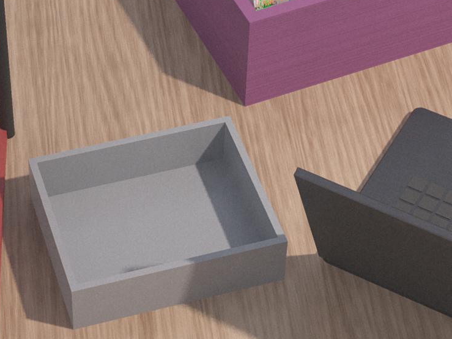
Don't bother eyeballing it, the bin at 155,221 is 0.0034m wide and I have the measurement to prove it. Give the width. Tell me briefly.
About 0.21m, going by the photo. Is 0.0034m a typo?
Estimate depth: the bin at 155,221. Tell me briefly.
About 1.59m from the camera.
